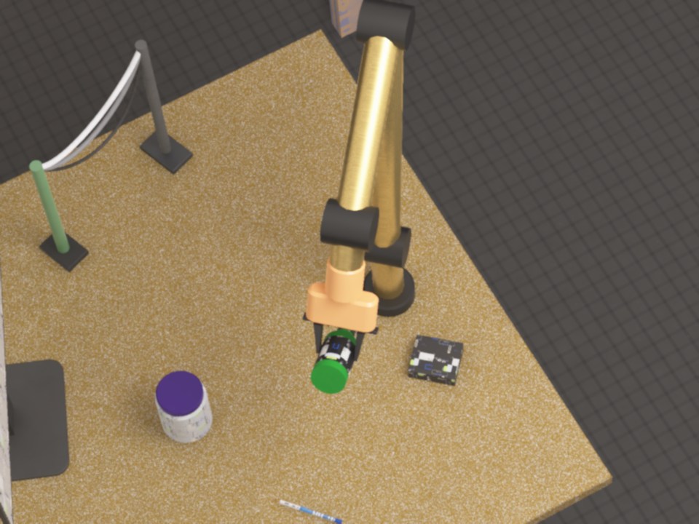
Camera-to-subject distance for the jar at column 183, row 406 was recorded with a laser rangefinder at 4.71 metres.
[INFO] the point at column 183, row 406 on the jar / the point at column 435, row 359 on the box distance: 0.52 metres
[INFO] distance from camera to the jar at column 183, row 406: 4.71 metres
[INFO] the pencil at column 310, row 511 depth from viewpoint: 4.73 metres
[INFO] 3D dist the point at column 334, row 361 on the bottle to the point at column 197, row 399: 0.43 metres
